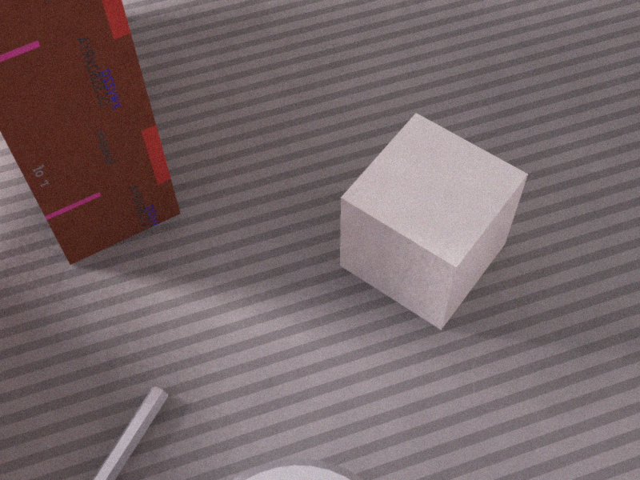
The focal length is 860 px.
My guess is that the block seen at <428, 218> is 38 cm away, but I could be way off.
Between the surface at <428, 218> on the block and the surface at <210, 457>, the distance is 13.8 cm.
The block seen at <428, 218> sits 35.9 cm from the camera.
